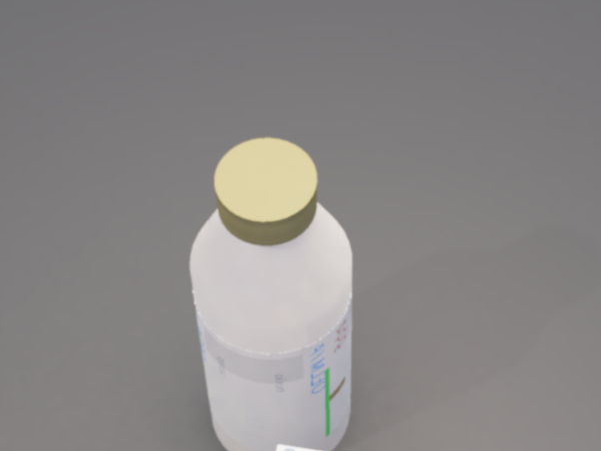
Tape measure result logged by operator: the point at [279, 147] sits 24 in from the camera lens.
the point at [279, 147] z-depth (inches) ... 24
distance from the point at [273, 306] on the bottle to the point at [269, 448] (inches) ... 5
